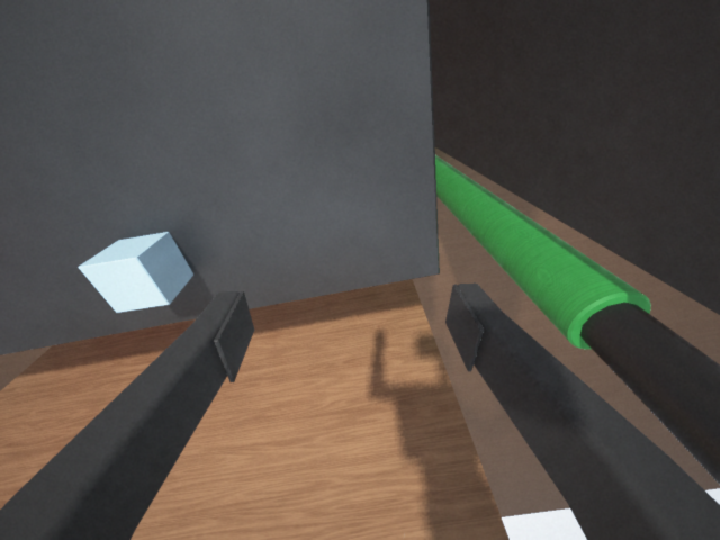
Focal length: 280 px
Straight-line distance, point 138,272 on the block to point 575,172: 44.4 cm.
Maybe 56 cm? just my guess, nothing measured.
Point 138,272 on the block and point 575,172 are 44.4 cm apart.
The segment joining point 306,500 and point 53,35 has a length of 45.2 cm.
